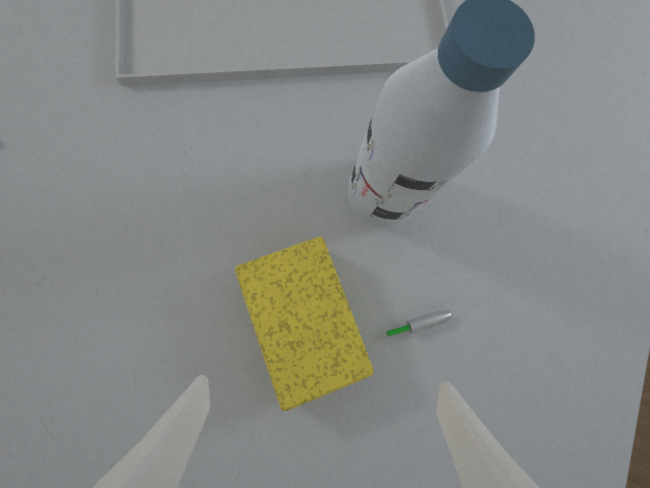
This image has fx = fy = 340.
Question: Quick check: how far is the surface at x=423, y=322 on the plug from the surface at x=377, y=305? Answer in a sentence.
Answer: From the surface at x=423, y=322 on the plug to the surface at x=377, y=305 it is 1.4 in.

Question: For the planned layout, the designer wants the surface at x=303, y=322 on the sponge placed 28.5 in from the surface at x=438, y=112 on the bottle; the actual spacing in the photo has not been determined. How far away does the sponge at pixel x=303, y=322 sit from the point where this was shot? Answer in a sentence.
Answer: The scene depth at the sponge at pixel x=303, y=322 is 8.7 in.

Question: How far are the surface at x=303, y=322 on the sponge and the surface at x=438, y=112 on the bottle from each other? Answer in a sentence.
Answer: Between the surface at x=303, y=322 on the sponge and the surface at x=438, y=112 on the bottle, the distance is 5.8 in.

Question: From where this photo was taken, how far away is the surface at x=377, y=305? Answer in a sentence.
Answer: In camera coordinates, the surface at x=377, y=305 has a depth of 10.3 in.

